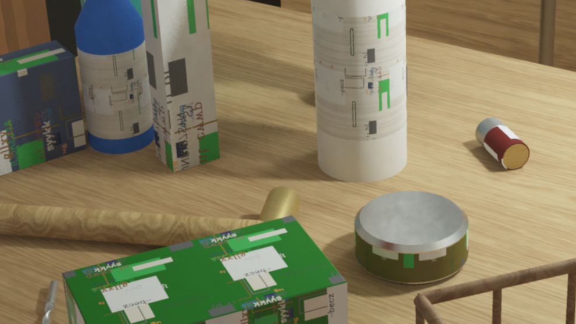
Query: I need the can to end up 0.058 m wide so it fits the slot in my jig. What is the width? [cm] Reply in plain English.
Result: I'd estimate 8.3 cm.
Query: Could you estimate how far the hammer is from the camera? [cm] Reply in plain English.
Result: Roughly 106.8 cm from the viewpoint.
